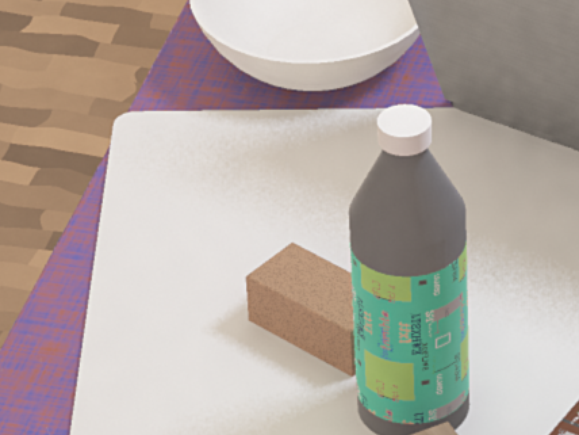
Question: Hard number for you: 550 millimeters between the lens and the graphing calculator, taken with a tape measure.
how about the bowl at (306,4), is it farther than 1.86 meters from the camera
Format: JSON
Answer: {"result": true}

